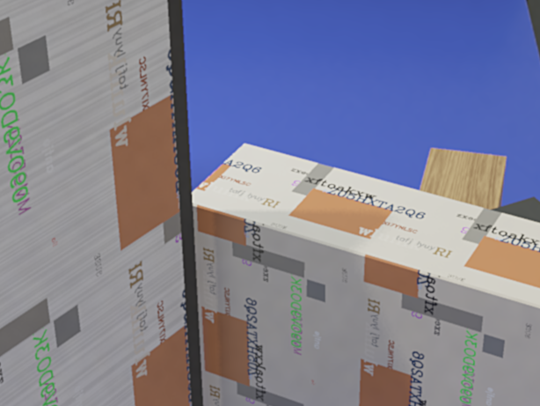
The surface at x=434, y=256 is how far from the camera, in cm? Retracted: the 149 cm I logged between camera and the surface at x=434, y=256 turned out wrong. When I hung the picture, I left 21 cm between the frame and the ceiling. 52.5 cm
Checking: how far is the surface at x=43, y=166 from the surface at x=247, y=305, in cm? 14.5 cm
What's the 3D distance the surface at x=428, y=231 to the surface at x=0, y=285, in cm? 18.2 cm
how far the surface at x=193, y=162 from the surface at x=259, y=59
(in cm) 20.7 cm
